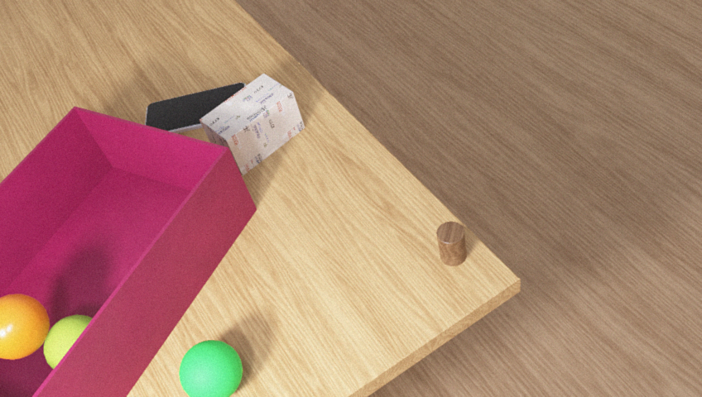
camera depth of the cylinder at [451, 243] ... 80 cm
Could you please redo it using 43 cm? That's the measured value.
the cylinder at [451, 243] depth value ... 43 cm
